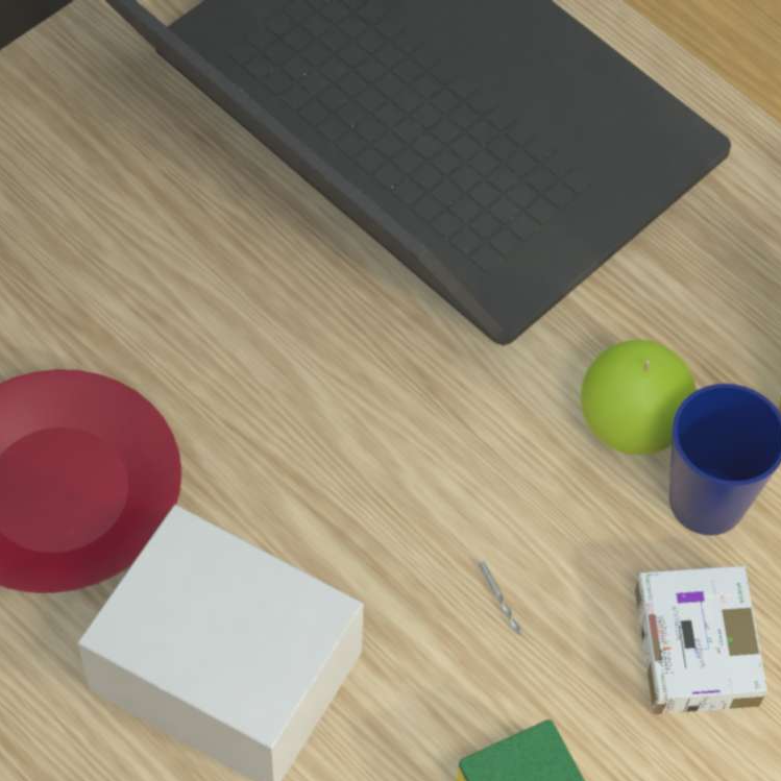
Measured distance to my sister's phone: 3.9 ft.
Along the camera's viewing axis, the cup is 4.4 ft out.
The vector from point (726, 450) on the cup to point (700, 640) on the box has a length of 0.4 ft.
